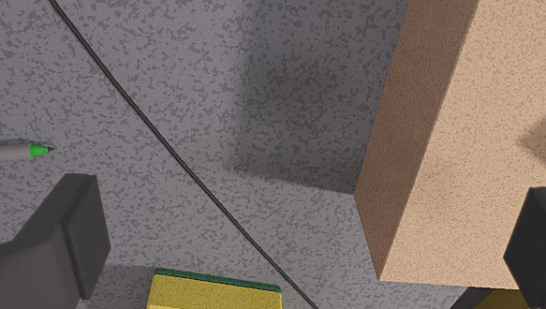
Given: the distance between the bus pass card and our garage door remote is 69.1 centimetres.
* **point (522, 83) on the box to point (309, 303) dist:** 27.7 centimetres
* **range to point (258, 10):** 28.6 centimetres
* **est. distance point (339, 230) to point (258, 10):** 19 centimetres
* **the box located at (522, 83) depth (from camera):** 22.6 centimetres
